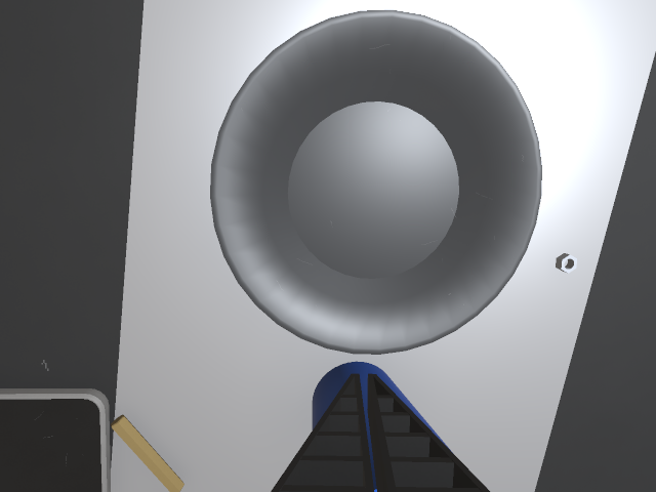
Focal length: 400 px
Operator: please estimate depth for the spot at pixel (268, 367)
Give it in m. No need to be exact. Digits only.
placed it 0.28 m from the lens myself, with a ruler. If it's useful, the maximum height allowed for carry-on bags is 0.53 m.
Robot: 0.28
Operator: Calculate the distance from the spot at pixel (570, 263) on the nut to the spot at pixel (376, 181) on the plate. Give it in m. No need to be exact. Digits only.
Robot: 0.16
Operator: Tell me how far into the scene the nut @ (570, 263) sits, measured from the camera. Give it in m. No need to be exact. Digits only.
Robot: 0.3
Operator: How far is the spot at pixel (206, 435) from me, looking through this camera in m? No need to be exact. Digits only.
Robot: 0.28
